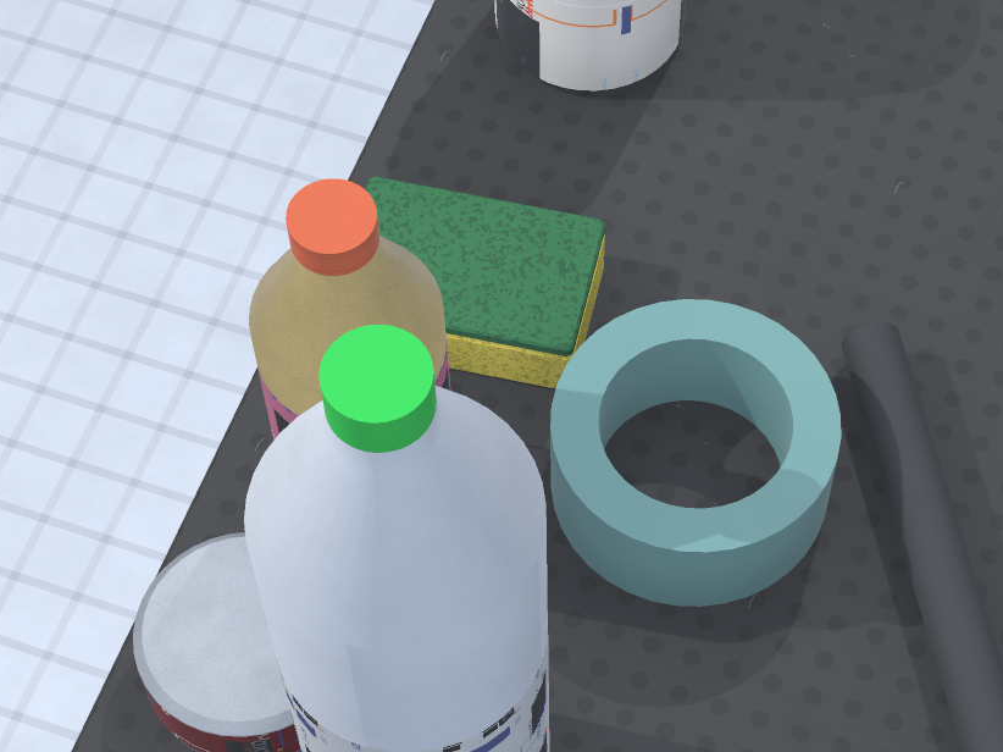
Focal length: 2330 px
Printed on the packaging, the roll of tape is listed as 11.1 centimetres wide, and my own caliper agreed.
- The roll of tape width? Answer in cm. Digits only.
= 11.1
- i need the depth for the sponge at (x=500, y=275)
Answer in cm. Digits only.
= 95.5
